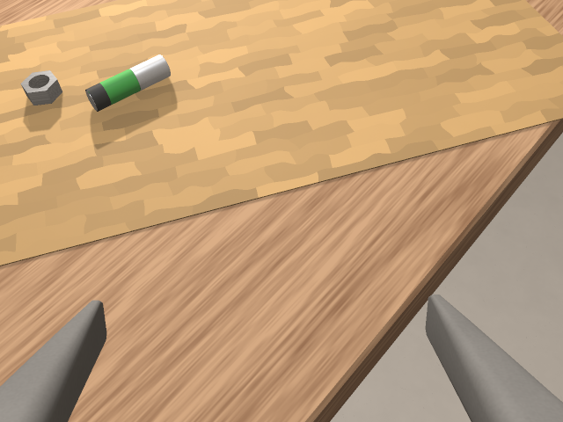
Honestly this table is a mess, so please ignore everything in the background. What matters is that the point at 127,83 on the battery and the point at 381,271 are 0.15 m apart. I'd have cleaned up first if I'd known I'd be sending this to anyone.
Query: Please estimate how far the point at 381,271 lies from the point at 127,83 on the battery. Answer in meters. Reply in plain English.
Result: The 3D distance between the point at 127,83 on the battery and the point at 381,271 comes to 0.15 m.
